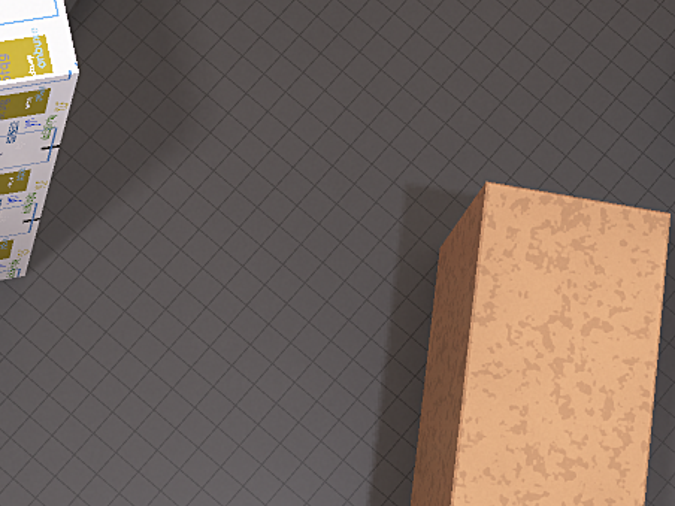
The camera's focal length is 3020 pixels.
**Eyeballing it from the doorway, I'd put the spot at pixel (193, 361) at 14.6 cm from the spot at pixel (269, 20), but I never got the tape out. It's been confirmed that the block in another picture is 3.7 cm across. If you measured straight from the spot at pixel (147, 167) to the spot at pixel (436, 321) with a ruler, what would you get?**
My estimate is 10.8 cm.

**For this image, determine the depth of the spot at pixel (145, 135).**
The camera is 99.8 cm from the spot at pixel (145, 135).

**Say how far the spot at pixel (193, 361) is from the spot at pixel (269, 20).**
I get 12.3 cm.

